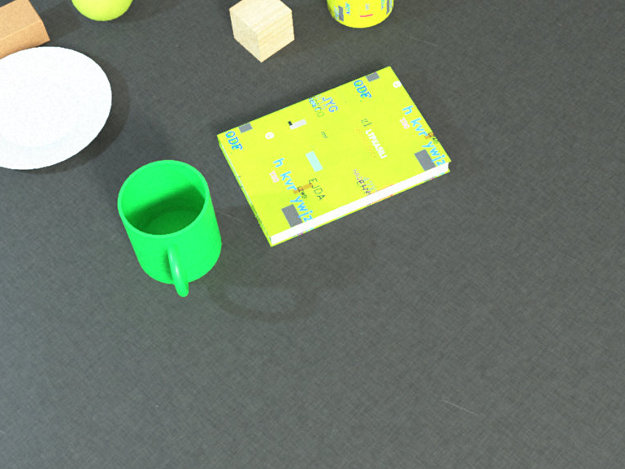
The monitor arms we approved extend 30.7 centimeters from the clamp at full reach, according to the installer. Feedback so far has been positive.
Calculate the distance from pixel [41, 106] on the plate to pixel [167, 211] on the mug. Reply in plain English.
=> Roughly 21 centimeters in a straight line.
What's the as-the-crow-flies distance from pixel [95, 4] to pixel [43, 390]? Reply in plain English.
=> Roughly 45.2 centimeters in a straight line.
